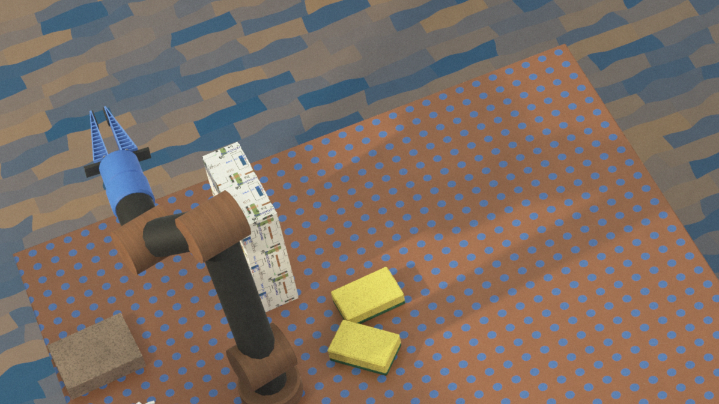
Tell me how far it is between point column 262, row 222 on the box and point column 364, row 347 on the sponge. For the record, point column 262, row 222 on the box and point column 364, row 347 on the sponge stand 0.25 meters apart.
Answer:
It comes to 0.25 meters.
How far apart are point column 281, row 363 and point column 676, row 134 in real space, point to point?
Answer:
It comes to 1.56 meters.
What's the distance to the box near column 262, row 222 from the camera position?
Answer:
It's 3.16 meters away.
